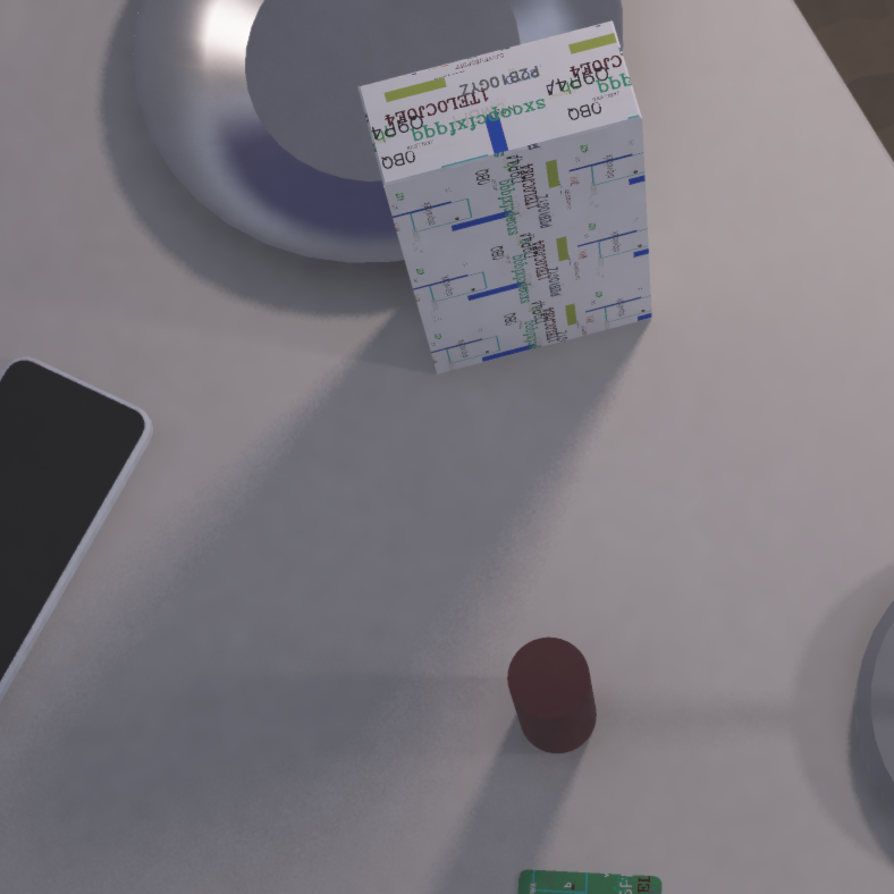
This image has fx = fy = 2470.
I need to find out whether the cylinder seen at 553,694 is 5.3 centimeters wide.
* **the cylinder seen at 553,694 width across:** 2.8 centimeters
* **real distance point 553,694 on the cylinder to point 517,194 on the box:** 18 centimeters
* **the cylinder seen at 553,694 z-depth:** 89.1 centimeters
